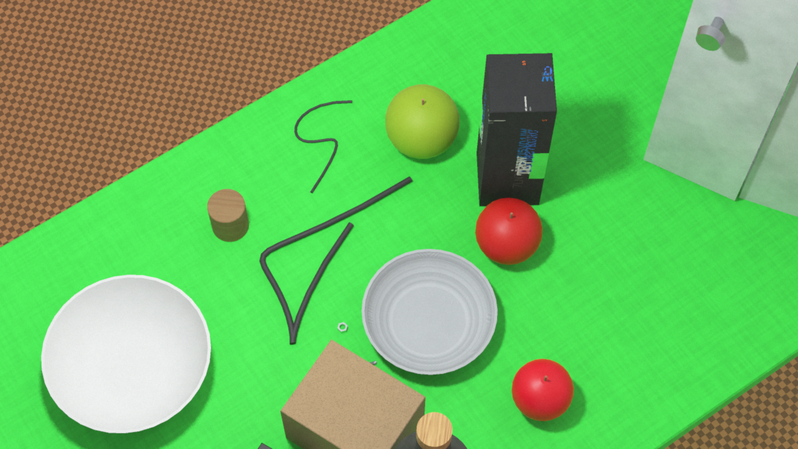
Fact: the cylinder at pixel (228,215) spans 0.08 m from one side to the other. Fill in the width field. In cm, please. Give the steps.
True span ≈ 8.0 cm (as stated)
So the width is 8.0 cm.
